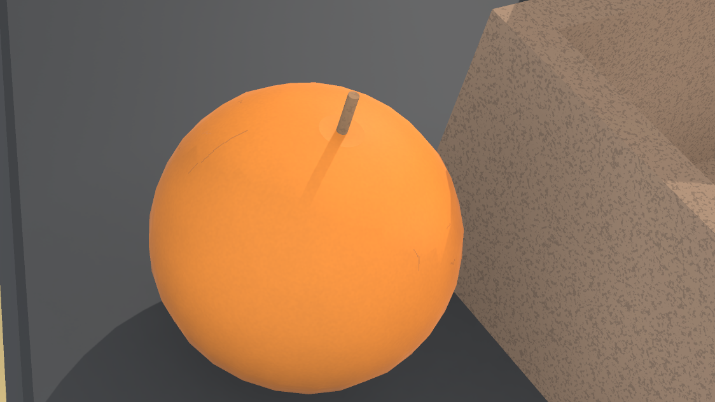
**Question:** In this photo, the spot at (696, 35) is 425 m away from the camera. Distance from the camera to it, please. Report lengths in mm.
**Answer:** That 425 m doesn't fit this picture. I'd estimate 425 millimetres.

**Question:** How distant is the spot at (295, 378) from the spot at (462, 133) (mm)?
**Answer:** Around 82 millimetres.

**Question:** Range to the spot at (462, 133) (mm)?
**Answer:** About 402 millimetres from the camera.

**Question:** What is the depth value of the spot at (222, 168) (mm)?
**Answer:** I'd say 347 millimetres.

